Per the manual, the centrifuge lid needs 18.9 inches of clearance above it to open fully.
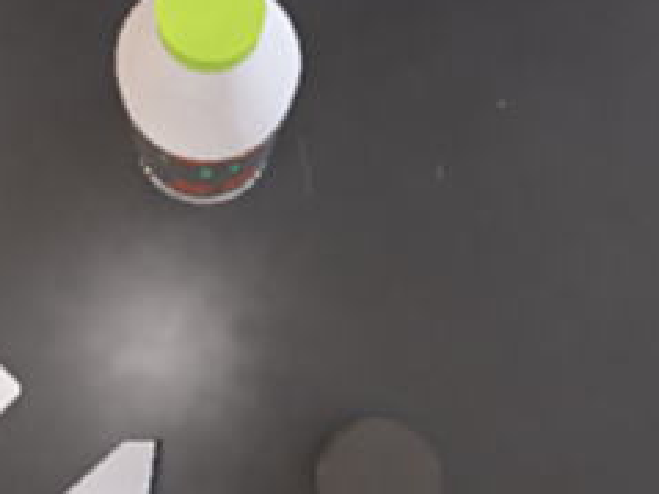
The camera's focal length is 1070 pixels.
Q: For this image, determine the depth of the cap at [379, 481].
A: 17.1 inches
